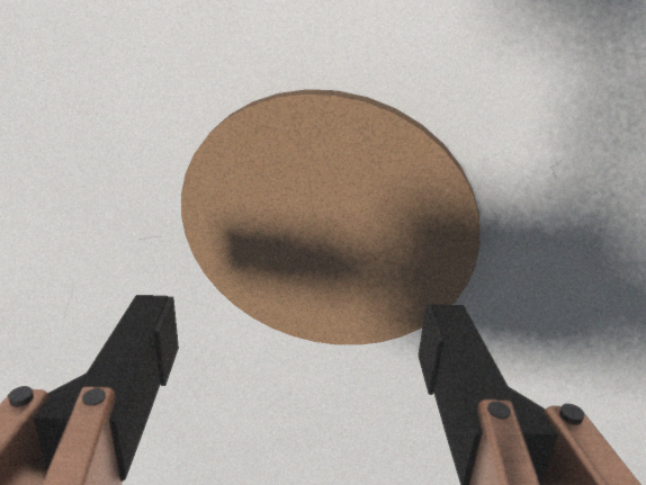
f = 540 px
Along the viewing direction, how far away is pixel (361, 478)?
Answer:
27.4 centimeters
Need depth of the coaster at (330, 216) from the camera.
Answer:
17.8 centimeters
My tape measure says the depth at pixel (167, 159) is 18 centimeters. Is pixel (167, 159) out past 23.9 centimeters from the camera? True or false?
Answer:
False
